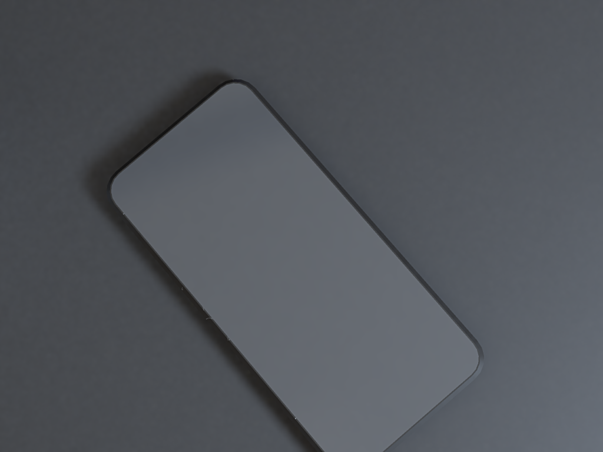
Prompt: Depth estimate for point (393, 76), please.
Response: 0.47 m

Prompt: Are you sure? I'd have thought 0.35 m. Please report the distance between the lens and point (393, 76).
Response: 0.47 m

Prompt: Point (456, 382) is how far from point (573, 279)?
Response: 0.06 m

